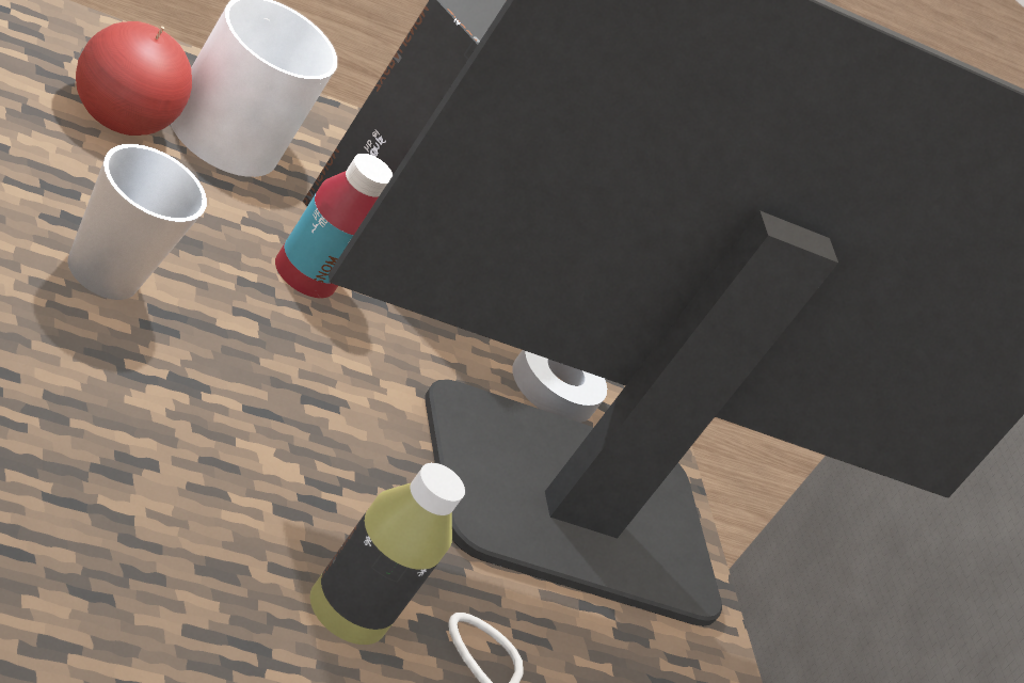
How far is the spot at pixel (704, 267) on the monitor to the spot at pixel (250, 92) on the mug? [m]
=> Roughly 0.38 metres.
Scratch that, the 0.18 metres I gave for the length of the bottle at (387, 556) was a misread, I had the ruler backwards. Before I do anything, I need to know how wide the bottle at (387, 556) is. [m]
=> Roughly 0.05 metres.
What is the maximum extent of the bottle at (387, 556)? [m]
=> Roughly 0.13 metres.
